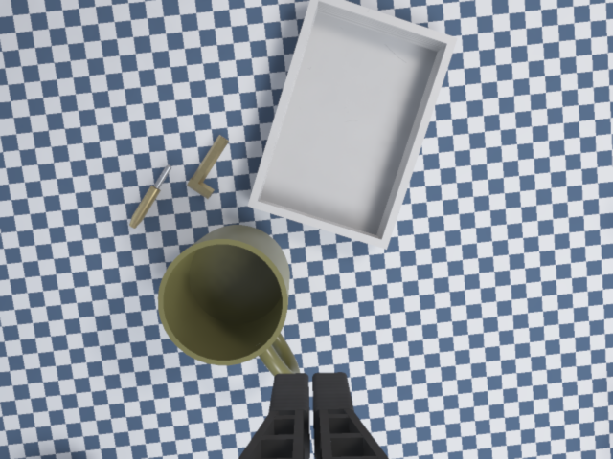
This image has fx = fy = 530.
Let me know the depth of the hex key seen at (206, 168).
Close to 0.357 metres.
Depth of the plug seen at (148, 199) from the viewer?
Roughly 0.358 metres from the viewpoint.
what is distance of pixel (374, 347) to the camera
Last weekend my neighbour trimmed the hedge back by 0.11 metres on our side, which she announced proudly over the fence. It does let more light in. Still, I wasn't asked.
Its depth is about 0.381 metres.
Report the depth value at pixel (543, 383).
Roughly 0.386 metres from the viewpoint.
